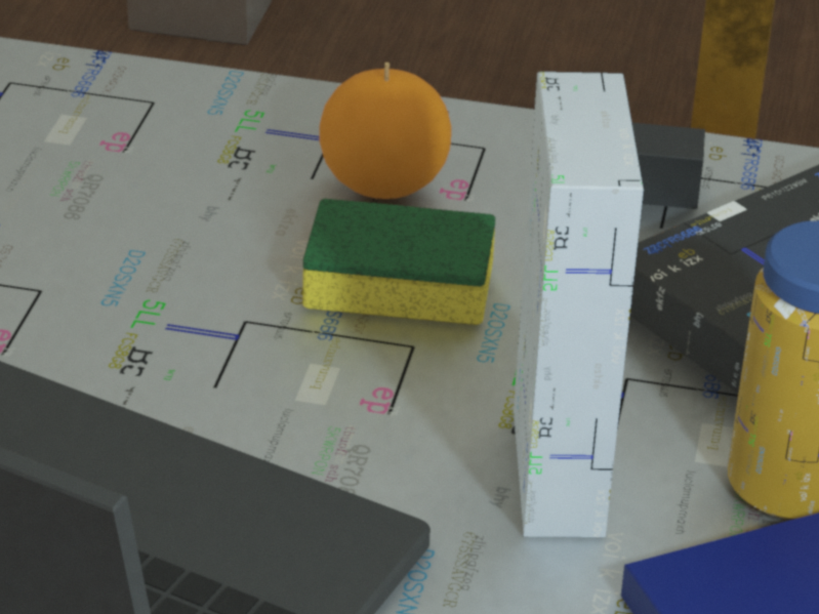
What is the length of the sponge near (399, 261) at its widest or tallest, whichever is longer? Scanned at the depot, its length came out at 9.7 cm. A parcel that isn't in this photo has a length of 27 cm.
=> 9.7 cm
